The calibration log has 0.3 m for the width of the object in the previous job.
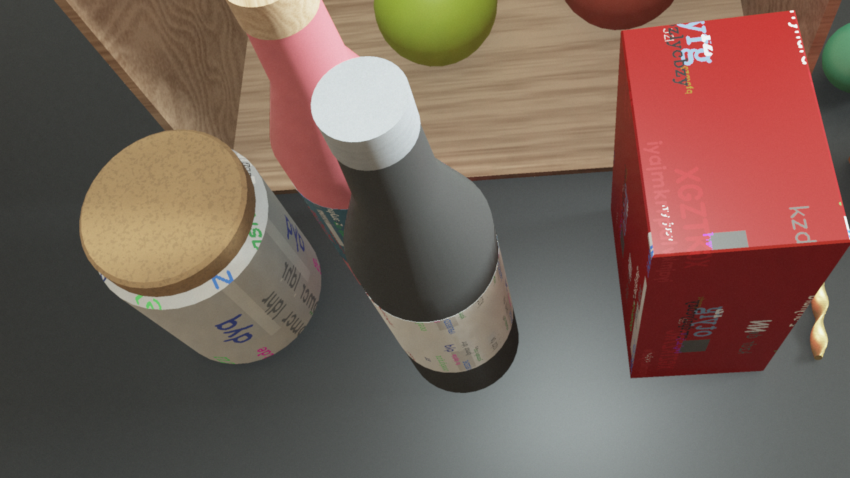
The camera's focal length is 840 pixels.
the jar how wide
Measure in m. 0.09 m.
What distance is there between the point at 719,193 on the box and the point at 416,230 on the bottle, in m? 0.11 m.
